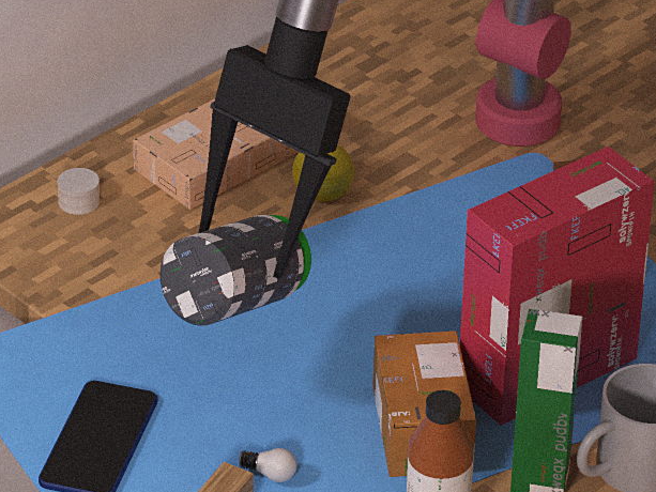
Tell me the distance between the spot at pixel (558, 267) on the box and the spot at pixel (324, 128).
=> 0.25 metres.
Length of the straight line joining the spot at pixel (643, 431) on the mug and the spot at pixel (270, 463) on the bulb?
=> 0.33 metres.
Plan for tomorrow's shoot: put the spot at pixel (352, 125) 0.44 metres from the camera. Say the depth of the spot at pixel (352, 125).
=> 3.3 metres.
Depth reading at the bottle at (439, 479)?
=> 2.74 metres.
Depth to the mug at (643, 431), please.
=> 2.82 metres.
